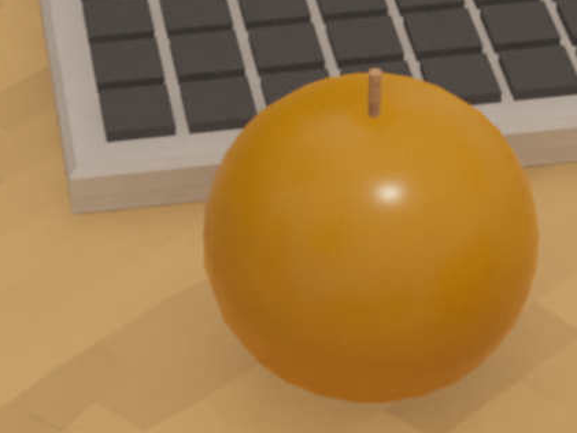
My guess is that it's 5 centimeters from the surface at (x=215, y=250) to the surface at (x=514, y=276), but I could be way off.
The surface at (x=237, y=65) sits 56.3 centimeters from the camera.
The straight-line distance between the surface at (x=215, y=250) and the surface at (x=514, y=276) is 5.9 centimeters.
